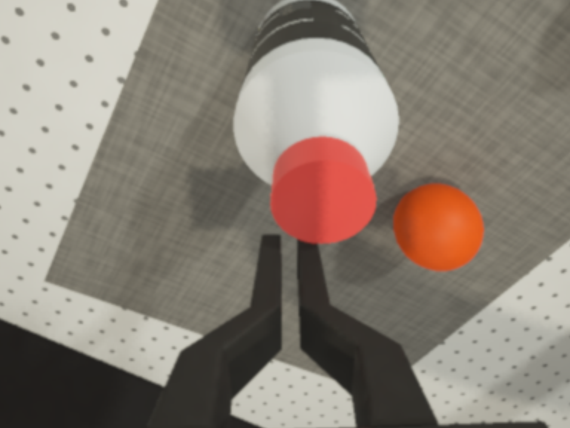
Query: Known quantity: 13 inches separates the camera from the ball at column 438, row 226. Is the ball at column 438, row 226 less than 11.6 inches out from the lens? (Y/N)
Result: N
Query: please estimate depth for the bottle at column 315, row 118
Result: 6.4 inches
